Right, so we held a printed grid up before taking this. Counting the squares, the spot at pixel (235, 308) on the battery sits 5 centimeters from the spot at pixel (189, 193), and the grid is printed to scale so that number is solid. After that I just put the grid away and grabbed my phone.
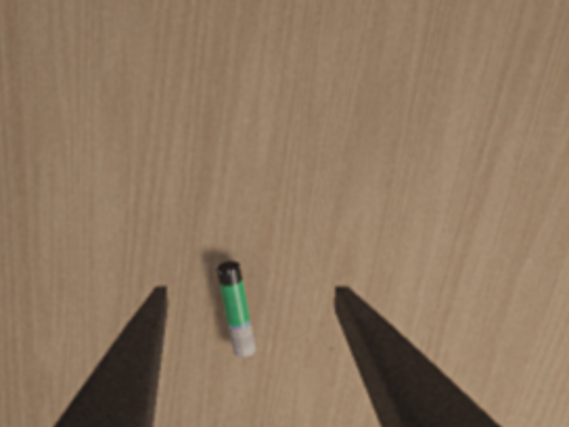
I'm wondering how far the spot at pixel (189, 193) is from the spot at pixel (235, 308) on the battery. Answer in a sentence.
The answer is 5 centimeters.
